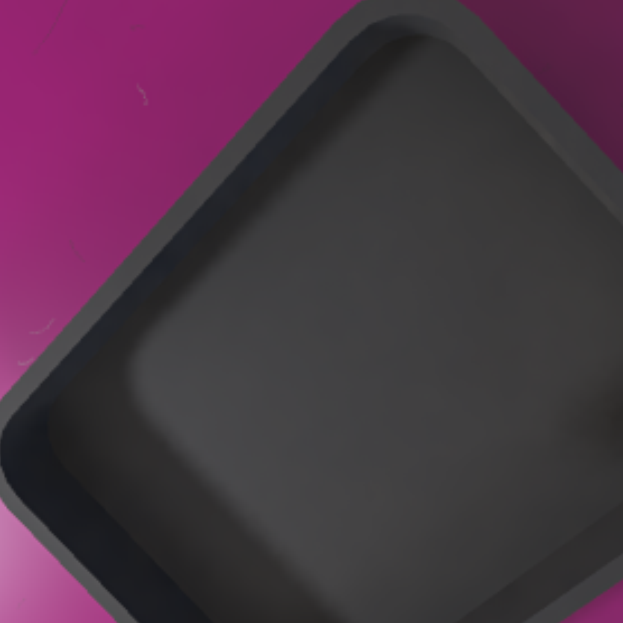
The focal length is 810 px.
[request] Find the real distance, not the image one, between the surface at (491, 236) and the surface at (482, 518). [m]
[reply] 0.064
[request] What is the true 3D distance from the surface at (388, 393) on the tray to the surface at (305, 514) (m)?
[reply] 0.037
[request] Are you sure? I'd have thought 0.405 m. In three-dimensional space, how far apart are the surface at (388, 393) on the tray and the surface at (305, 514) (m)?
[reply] 0.037
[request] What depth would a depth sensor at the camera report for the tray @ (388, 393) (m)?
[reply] 0.182
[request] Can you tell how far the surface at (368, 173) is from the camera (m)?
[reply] 0.176
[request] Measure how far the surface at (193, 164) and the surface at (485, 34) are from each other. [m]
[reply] 0.072
